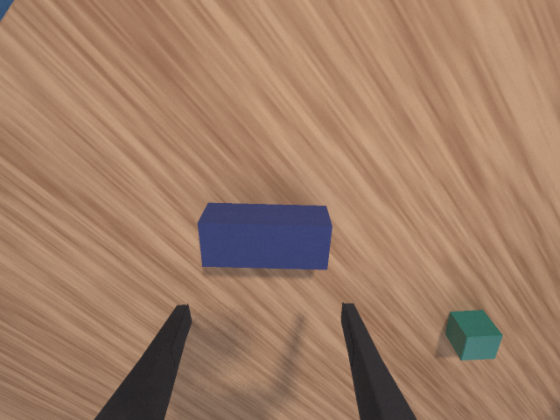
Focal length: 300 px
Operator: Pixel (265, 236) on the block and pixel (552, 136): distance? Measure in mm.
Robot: 176
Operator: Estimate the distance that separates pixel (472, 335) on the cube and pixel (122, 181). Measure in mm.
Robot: 261
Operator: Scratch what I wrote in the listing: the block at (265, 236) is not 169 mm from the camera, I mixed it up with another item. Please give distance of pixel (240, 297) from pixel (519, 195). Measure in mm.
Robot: 202
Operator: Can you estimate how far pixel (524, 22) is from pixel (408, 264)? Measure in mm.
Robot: 151
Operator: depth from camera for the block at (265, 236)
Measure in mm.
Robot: 174
